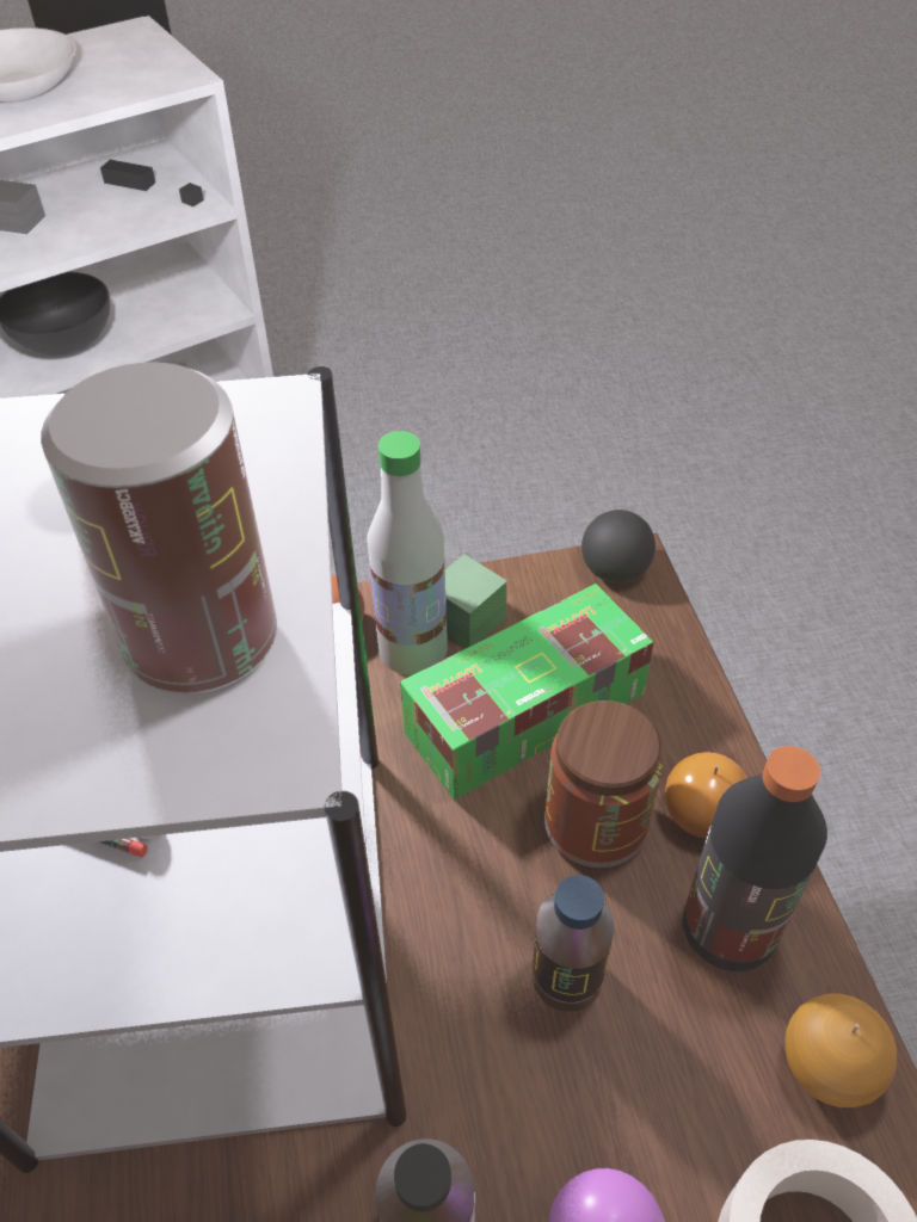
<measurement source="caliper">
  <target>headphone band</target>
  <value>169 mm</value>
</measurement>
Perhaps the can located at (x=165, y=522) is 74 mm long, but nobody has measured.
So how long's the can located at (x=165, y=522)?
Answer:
Roughly 131 mm.
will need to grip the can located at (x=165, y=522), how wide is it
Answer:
About 64 mm.
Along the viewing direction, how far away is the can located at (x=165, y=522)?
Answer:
Depth: 373 mm.
